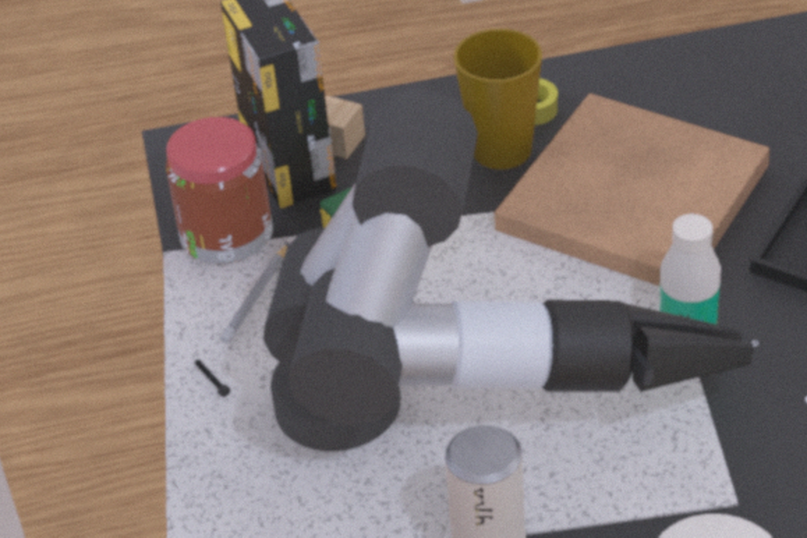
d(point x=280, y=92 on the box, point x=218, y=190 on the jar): 0.1m
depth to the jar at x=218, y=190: 1.5m
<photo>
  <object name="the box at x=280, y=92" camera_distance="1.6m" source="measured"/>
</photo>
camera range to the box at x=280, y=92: 1.6m
